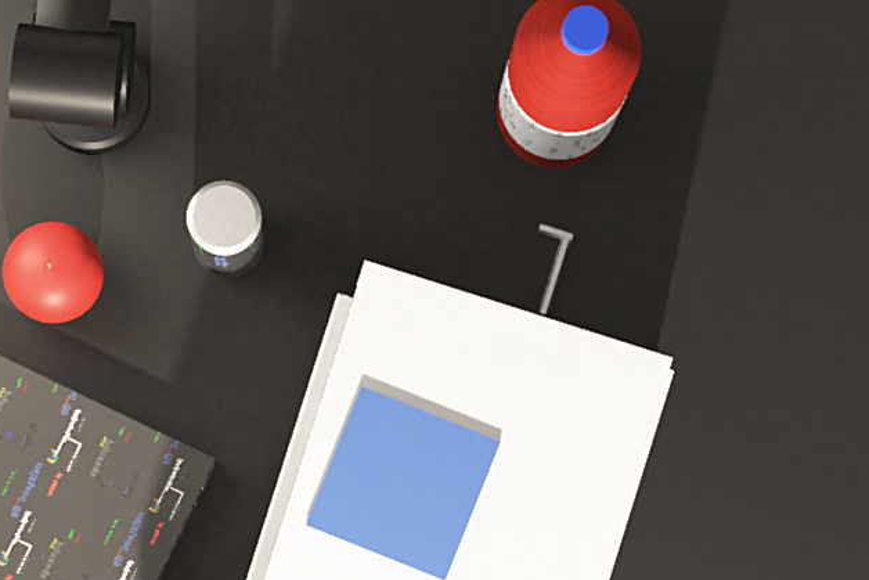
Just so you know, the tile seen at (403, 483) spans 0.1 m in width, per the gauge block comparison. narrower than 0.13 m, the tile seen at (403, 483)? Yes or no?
yes
